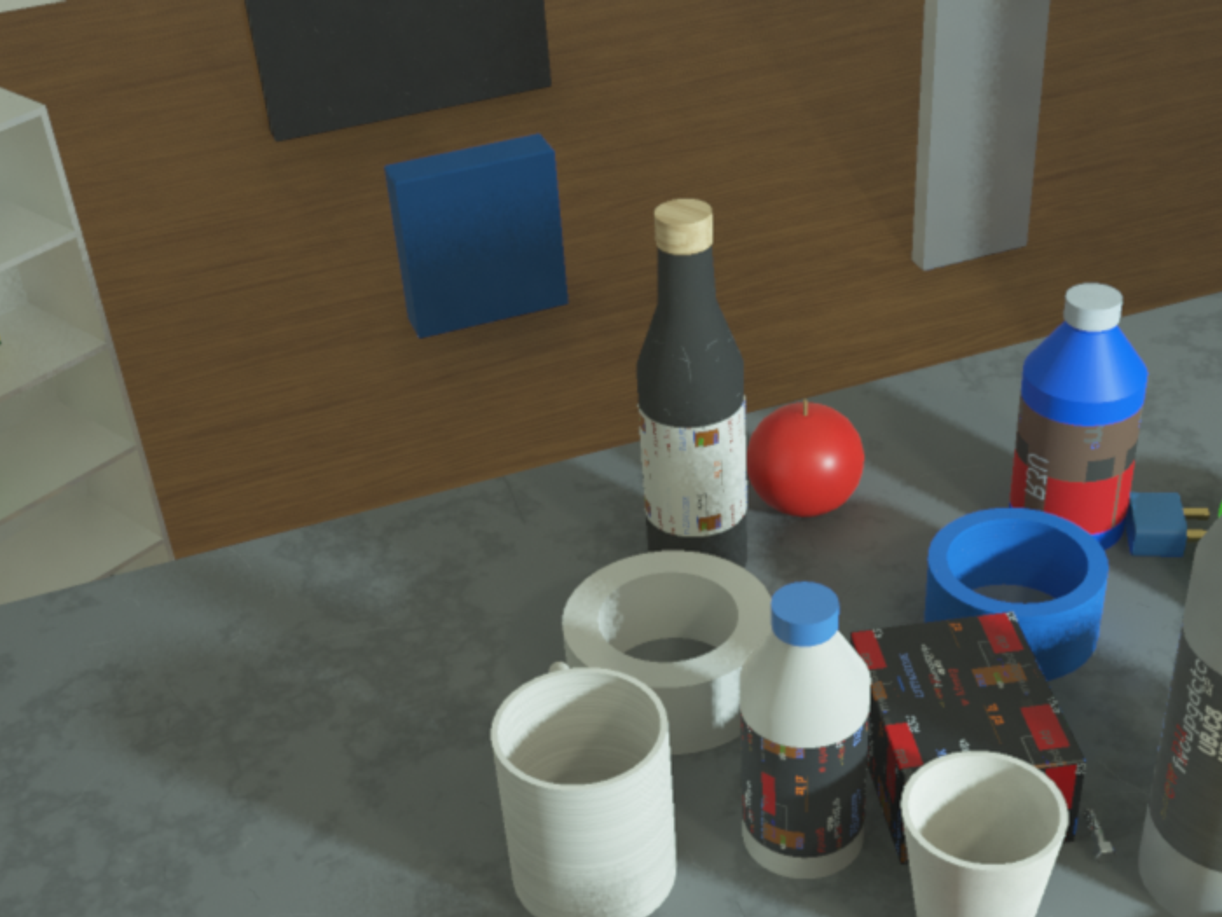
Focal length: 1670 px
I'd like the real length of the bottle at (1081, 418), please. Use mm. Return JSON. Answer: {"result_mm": 136}
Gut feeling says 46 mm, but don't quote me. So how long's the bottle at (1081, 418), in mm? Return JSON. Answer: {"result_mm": 136}
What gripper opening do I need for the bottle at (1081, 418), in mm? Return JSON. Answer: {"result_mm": 66}
